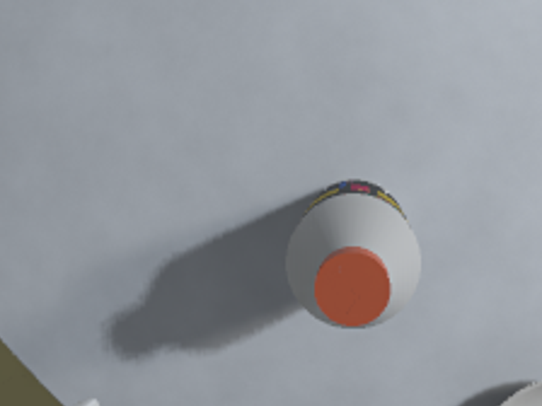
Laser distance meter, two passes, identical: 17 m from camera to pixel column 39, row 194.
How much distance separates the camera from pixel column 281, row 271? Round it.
16 in

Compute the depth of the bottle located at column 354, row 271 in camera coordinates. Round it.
10 in

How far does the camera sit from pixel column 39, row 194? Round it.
That 17 m doesn't fit this picture. I'd estimate 17 in.

